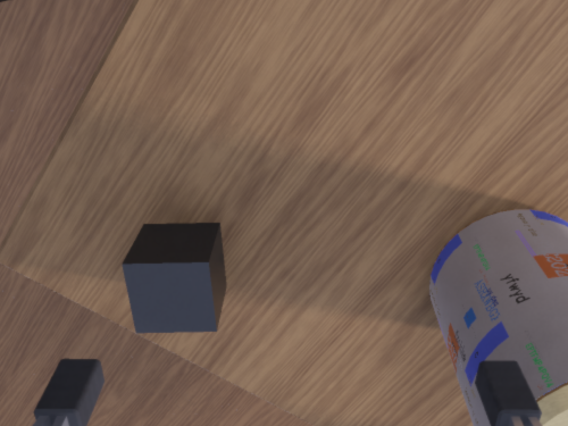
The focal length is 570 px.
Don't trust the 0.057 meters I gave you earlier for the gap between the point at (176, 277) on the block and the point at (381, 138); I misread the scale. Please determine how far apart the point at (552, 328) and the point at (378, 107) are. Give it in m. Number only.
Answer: 0.108
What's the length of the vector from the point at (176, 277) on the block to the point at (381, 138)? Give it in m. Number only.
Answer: 0.102
